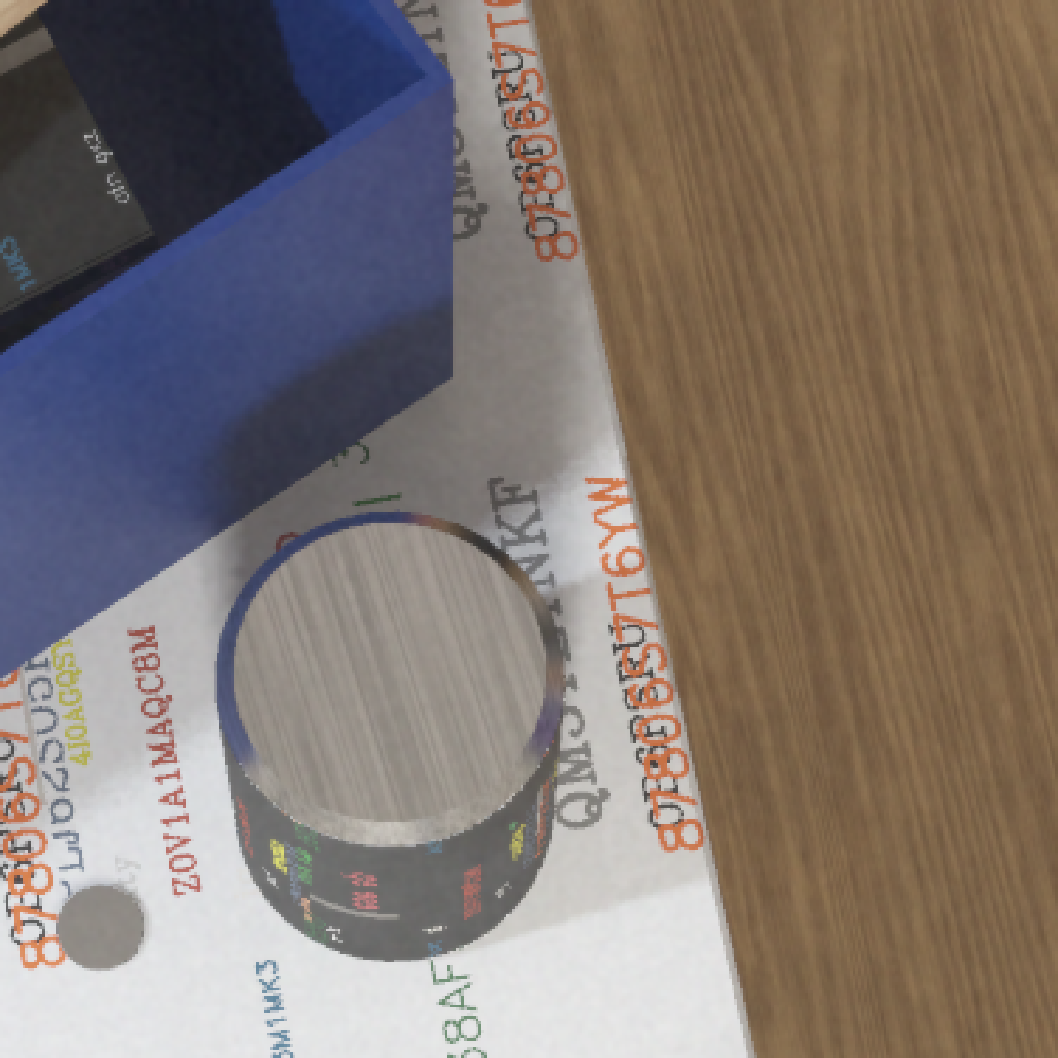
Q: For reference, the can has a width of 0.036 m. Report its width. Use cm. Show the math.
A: Real span = 3.6 cm, as given
There's nothing to calculate: the width is 3.6 cm.
